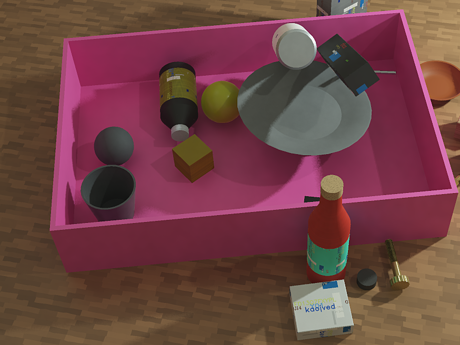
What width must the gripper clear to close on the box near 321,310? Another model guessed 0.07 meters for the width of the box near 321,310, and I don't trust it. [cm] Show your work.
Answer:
Depth ≈ 123.1 cm
Edge pixels: (293, 313), (349, 306)
Apparent span = √((349 − 293)² + (313 − 306)²) = 56 px
Focal length ≈ 840 px
Real span = depth × apparent span / focal length = 123.1 × 56 / 840 = 8.2 cm
